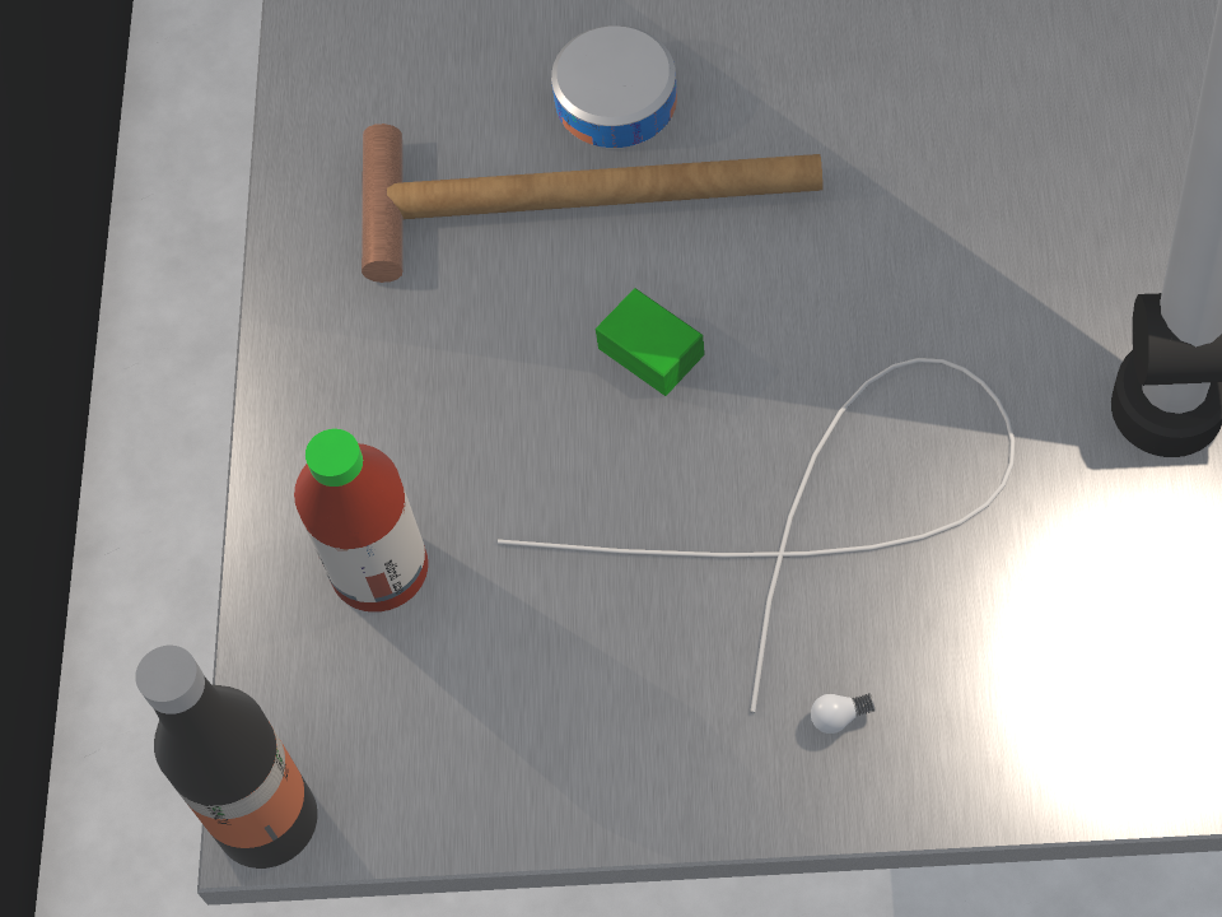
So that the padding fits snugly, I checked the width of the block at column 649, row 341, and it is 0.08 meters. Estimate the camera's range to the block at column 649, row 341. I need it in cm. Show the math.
Actual size ≈ 8.0 cm (from the question)
Edges: (611, 313), (691, 370)
Apparent size = √((691 - 611)² + (370 - 313)²) = 98 px
Focal length ≈ 2190 px
Distance from the camera = focal length · actual size / apparent size = 2190 · 8.0 / 98 = 178.8 cm
